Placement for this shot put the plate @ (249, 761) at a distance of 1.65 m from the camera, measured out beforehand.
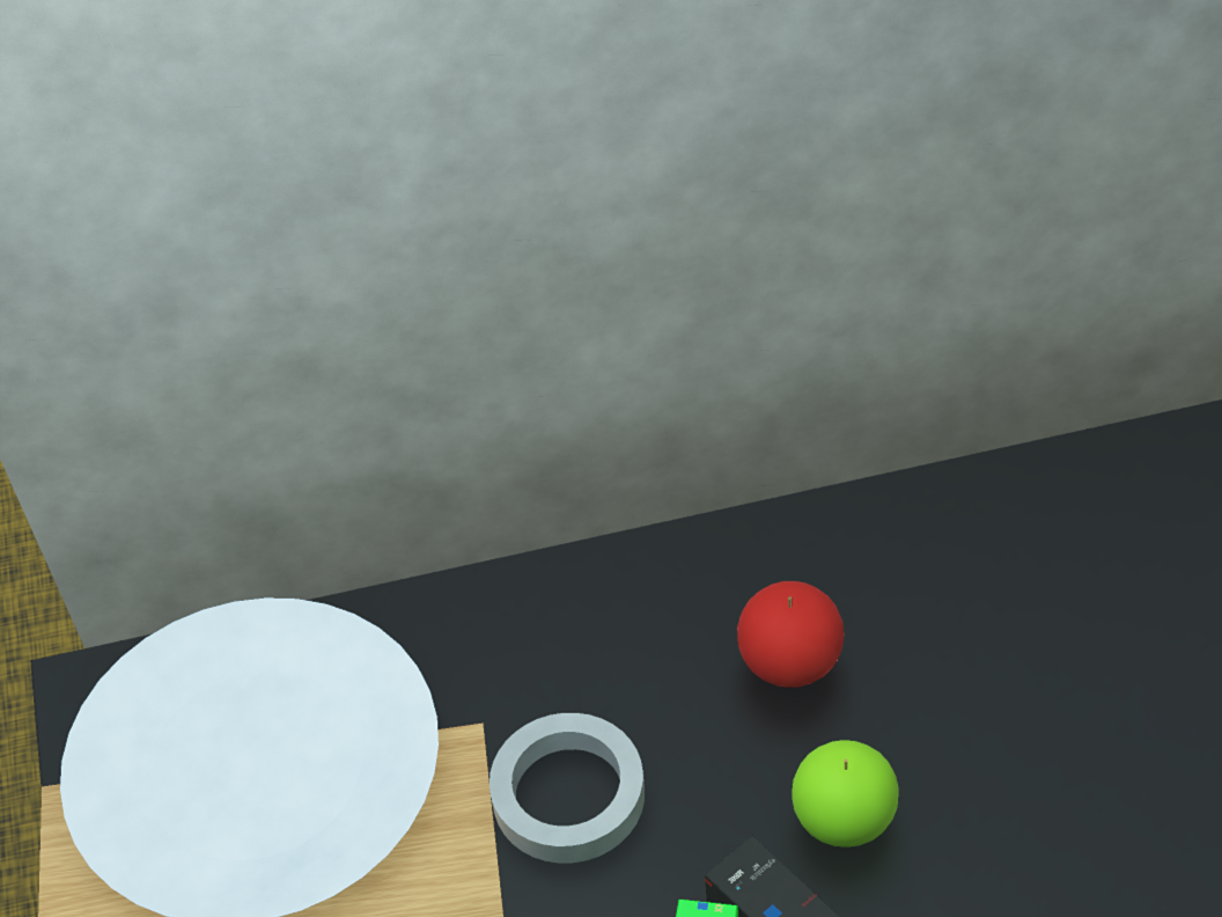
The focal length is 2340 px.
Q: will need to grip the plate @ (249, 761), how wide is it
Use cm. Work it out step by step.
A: Depth = 165.0 cm (as stated)
Edge pixels: (71, 832), (429, 689)
Size in pixels = sqrt((429 - 71)^2 + (832 - 689)^2) = 386 px
True size = depth * size in pixels / focal length = 165.0 * 386 / 2340 = 27.2 cm
